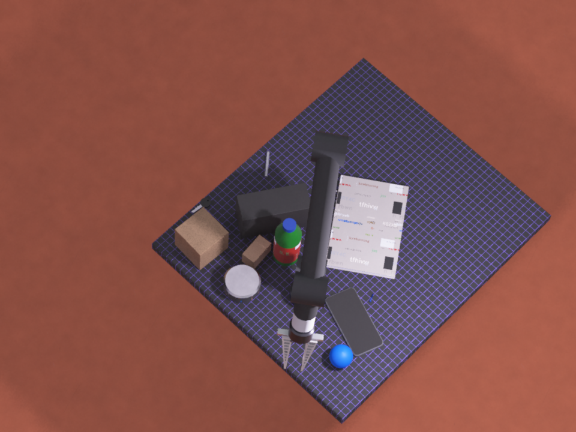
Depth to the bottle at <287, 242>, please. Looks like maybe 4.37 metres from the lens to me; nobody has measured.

3.89 metres

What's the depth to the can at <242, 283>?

3.93 metres

